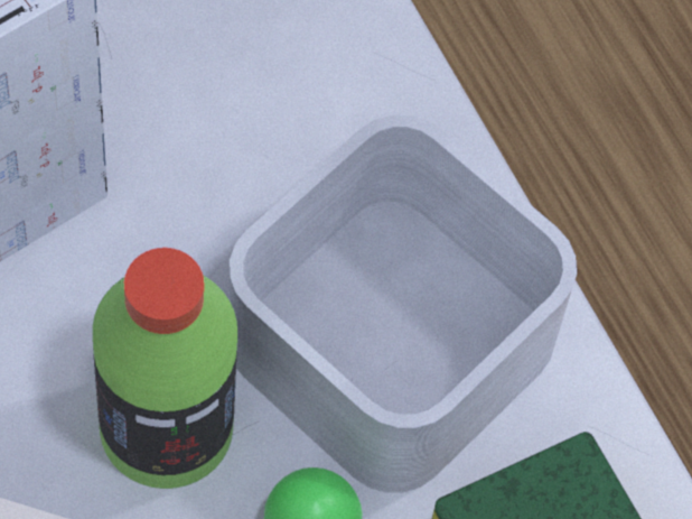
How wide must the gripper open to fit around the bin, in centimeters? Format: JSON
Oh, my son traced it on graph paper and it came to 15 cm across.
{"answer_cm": 15}

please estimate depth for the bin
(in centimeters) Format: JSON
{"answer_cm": 126.2}

